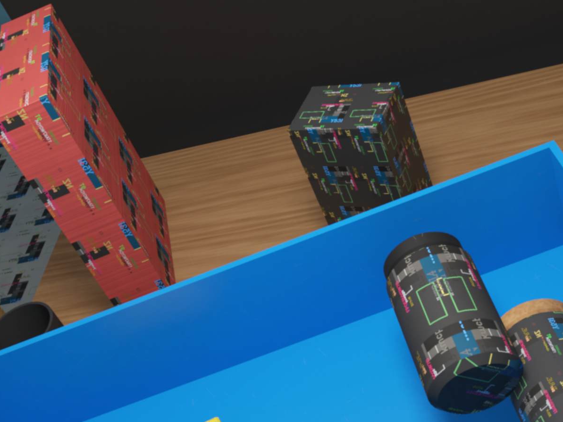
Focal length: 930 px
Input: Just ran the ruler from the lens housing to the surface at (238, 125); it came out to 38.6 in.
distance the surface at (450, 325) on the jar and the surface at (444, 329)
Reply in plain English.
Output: Measured in 3D, the distance from the surface at (450, 325) on the jar to the surface at (444, 329) is 0.2 in.
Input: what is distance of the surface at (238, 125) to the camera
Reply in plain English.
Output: Seen from the camera, the surface at (238, 125) lies at a depth of 38.6 in.
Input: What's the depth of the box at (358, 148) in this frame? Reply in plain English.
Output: The scene depth at the box at (358, 148) is 26.3 in.
